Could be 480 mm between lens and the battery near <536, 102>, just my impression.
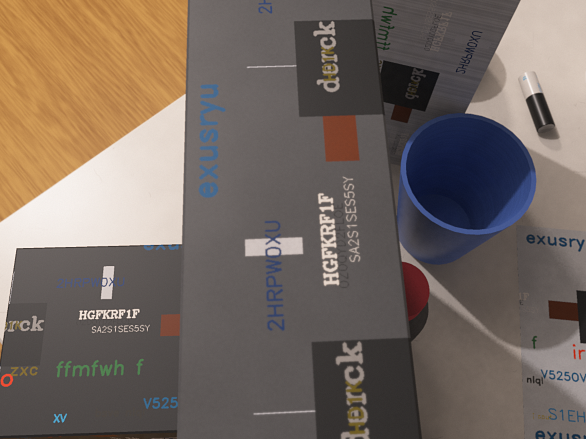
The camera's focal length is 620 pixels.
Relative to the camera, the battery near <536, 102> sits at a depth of 491 mm.
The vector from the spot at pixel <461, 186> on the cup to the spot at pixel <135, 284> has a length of 285 mm.
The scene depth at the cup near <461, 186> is 452 mm.
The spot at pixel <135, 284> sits 238 mm from the camera.
